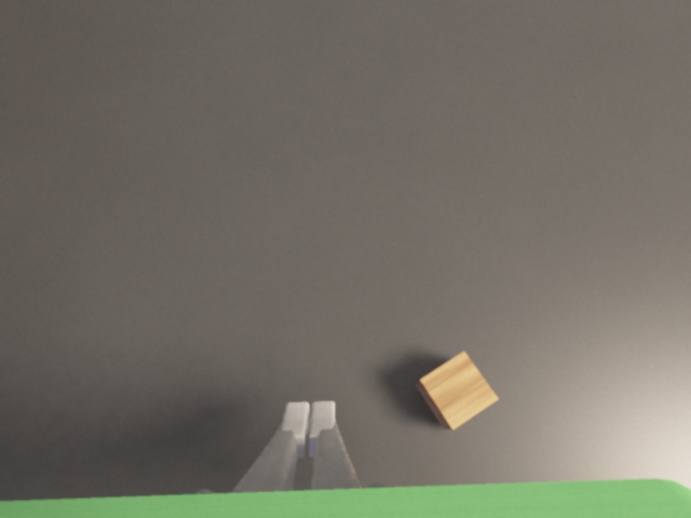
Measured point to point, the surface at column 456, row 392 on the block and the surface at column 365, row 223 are 3.9 in apart.
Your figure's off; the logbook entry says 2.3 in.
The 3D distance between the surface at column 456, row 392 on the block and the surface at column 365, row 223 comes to 2.3 in.
